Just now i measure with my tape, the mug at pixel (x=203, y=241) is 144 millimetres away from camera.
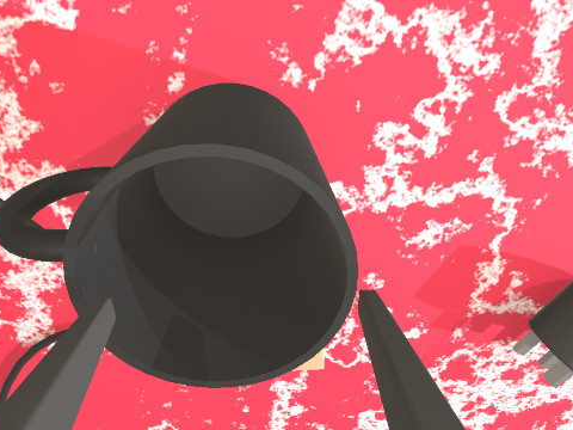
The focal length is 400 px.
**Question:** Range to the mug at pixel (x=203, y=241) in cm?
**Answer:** 14.4 centimeters

